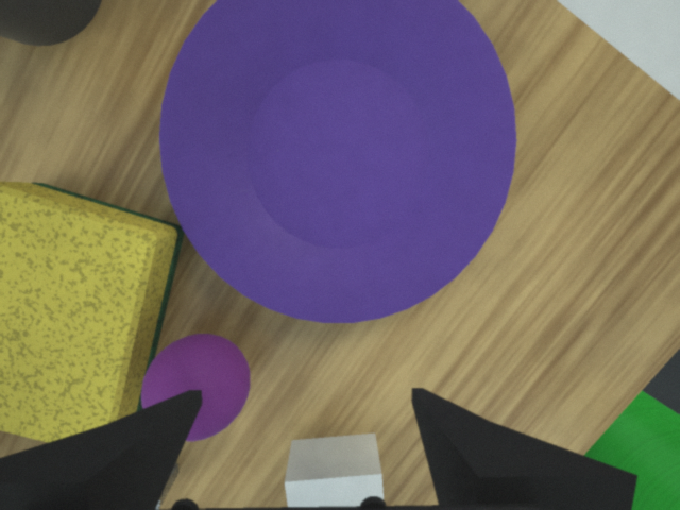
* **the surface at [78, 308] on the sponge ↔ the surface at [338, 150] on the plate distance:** 0.122 m.
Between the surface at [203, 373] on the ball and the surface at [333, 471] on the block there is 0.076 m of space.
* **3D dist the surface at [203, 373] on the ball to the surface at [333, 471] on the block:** 0.076 m.
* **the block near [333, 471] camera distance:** 0.151 m.
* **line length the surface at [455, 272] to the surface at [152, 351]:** 0.143 m.
